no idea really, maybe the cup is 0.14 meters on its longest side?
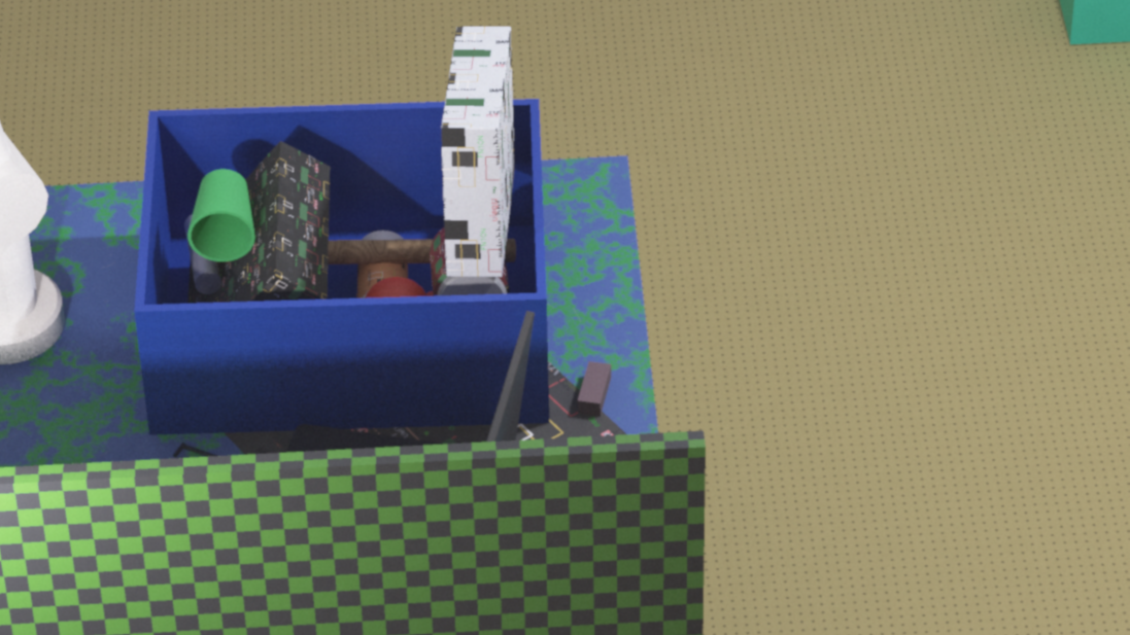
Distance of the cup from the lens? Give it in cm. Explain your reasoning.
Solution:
True size ≈ 9.1 cm
Opposite edges: (220, 170), (220, 260)
Size in the image = 260 - 170 = 90 px
Focal length ≈ 4010 px
Depth = focal length × true size / size in the image = 4010 × 9.1 / 90 = 405.5 cm
